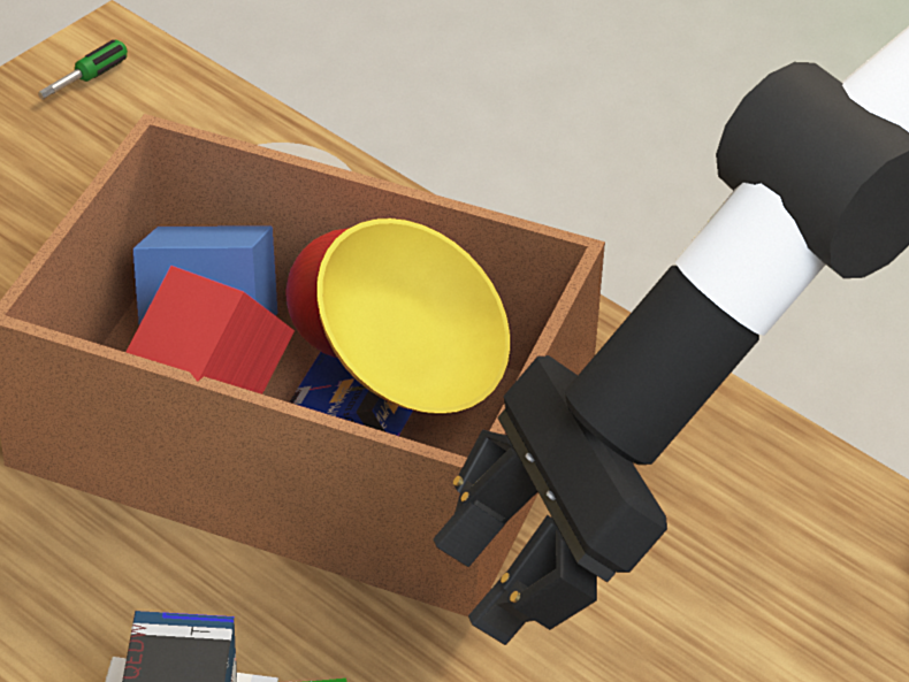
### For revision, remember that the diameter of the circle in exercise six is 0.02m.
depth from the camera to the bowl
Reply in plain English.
1.48m.

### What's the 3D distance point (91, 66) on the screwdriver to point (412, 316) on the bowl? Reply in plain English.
Roughly 0.41m in a straight line.

